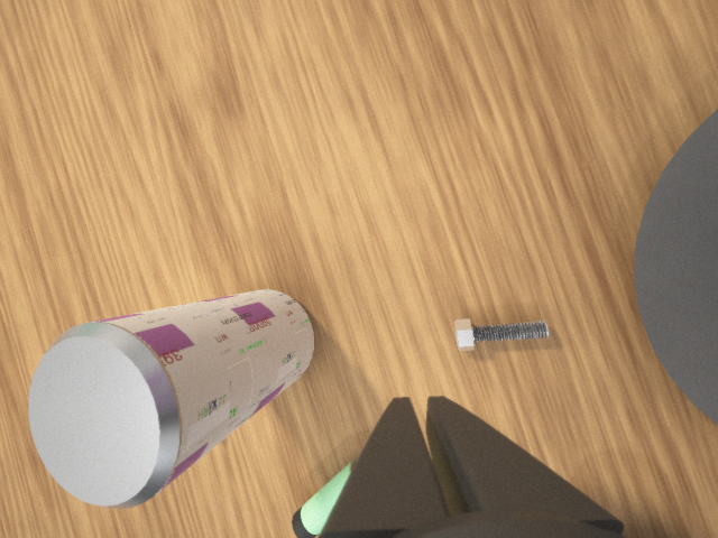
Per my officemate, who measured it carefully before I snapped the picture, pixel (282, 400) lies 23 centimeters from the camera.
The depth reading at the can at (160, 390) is 11 centimeters.
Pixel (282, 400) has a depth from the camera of 23 centimeters.
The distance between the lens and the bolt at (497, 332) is 18 centimeters.
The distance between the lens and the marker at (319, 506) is 21 centimeters.
